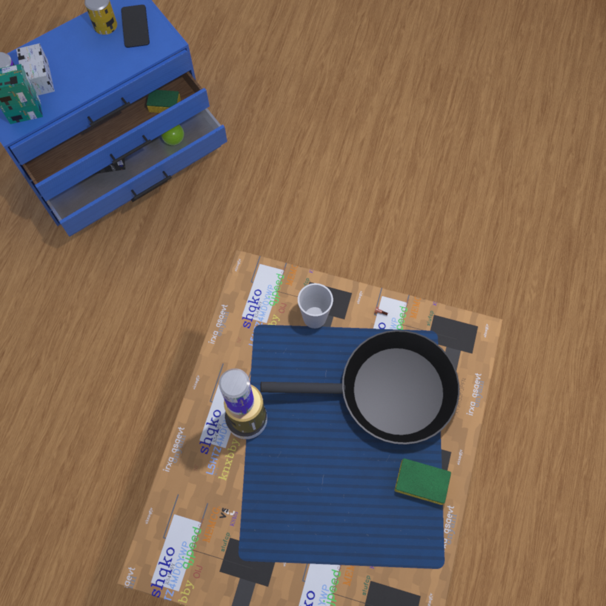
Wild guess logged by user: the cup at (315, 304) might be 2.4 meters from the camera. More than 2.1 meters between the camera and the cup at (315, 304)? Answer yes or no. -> no
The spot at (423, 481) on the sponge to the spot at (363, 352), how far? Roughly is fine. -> 0.3 meters
